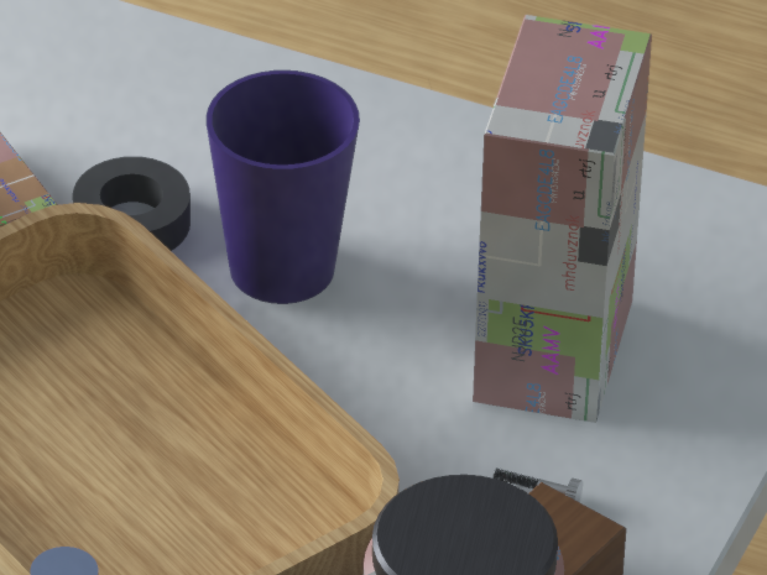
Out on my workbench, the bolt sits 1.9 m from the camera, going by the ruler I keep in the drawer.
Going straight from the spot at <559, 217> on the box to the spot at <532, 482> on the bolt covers 0.11 m.
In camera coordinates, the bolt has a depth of 1.9 m.
